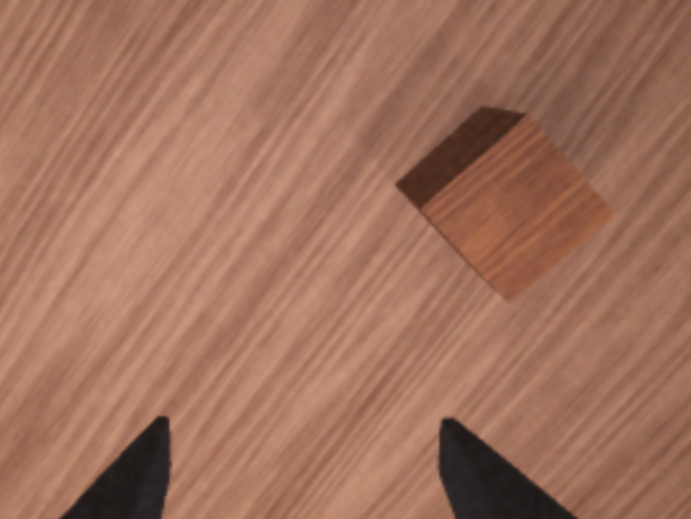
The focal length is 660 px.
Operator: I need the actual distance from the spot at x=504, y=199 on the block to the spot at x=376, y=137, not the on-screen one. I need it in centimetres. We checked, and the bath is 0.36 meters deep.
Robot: 6.5
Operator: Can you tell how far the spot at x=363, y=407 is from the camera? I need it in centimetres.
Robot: 32.2
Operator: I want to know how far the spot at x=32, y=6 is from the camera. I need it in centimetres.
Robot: 25.2
